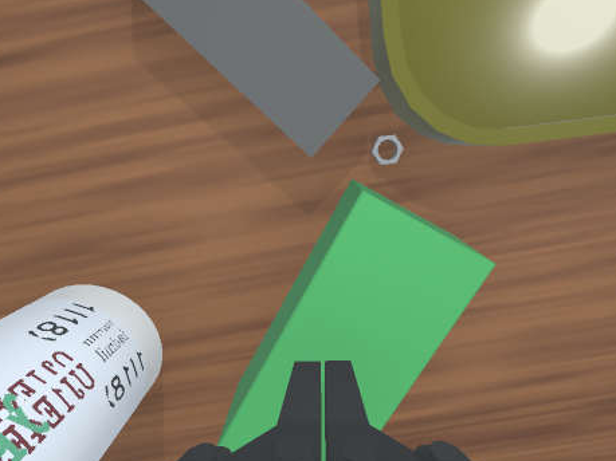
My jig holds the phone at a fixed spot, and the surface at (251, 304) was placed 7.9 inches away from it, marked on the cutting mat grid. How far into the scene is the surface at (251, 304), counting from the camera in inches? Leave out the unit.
7.9
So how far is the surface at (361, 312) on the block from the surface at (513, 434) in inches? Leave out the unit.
5.8
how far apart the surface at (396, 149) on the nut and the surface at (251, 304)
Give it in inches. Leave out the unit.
4.2
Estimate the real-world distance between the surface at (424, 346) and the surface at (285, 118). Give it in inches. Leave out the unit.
4.1
